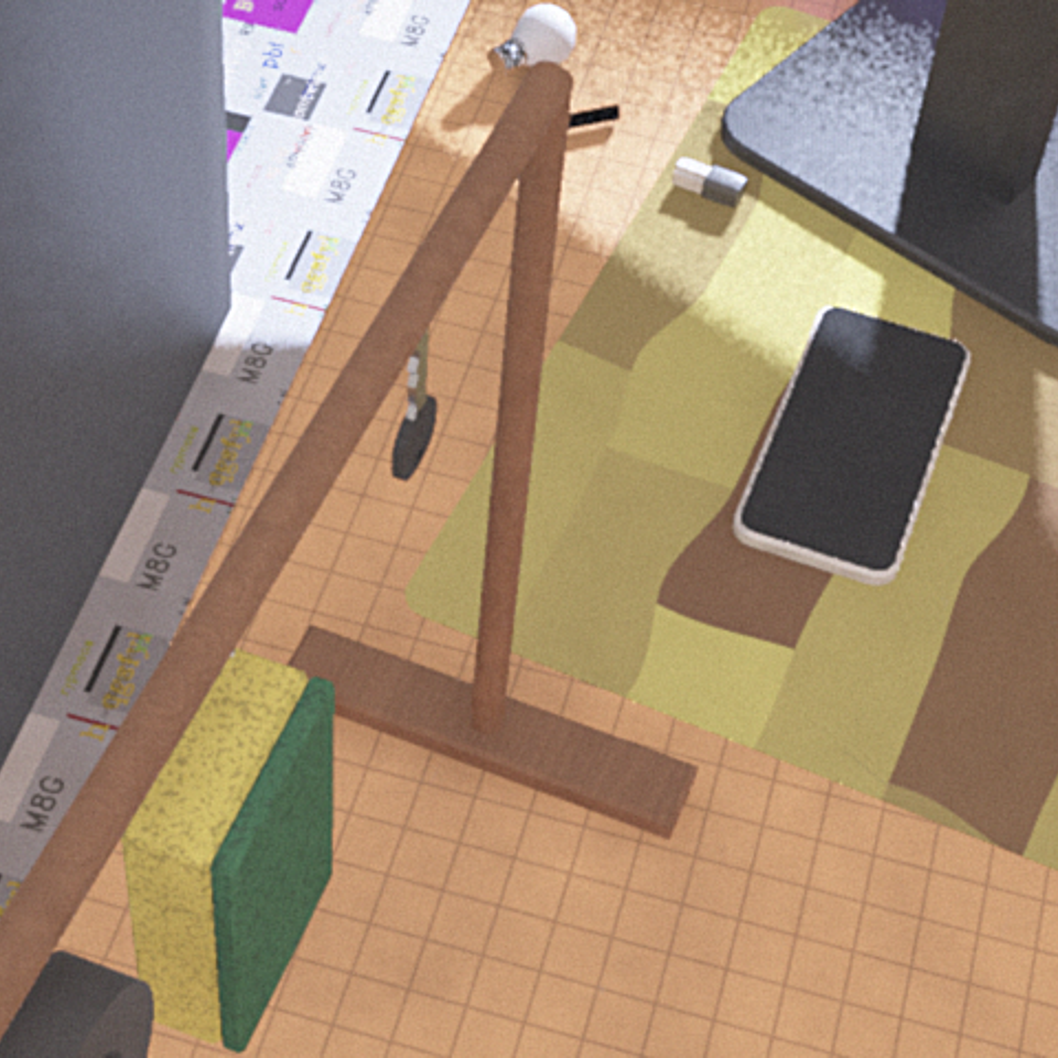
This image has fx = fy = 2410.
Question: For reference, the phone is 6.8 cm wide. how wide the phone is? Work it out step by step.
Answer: Physical size = 6.8 cm (from the question)
There's nothing to calculate: the width is 6.8 cm.
